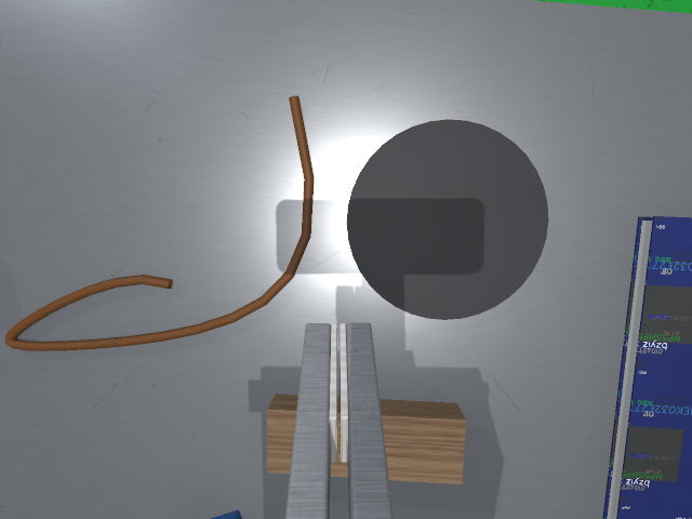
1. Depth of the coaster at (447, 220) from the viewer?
184 mm.
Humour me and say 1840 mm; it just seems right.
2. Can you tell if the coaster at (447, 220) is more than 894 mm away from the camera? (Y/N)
N.
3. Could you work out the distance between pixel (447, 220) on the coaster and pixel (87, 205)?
187 mm.
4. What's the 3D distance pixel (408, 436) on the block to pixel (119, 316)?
164 mm.
